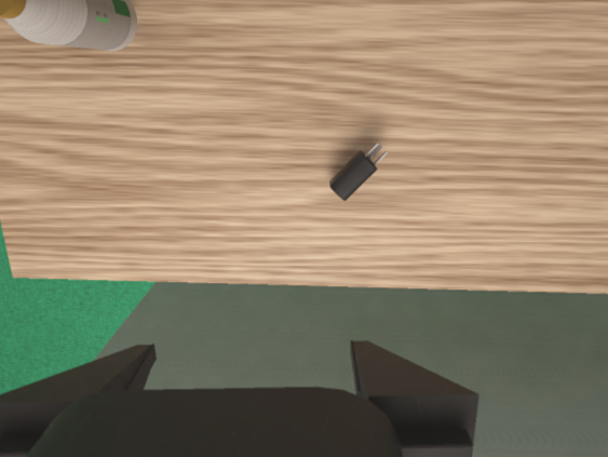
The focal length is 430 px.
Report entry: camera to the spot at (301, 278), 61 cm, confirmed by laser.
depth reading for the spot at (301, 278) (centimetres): 61
